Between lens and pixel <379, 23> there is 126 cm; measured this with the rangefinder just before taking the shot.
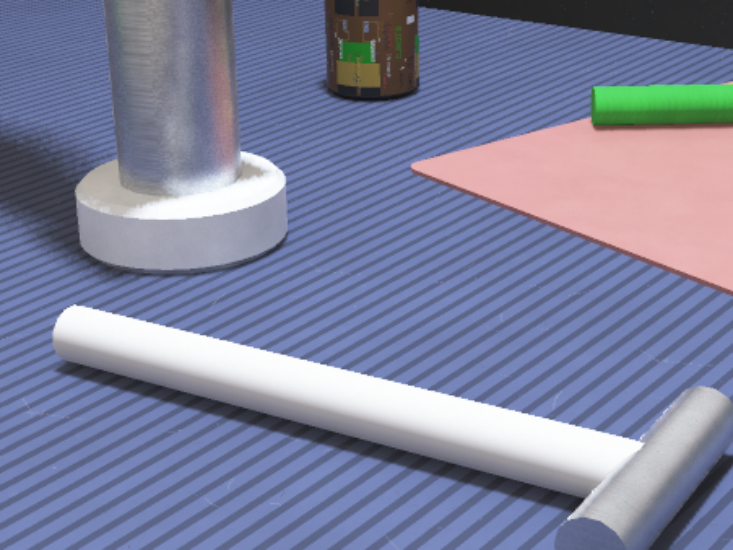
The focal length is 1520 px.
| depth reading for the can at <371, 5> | 125 cm |
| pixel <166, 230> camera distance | 92 cm |
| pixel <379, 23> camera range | 126 cm |
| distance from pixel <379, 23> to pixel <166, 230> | 41 cm |
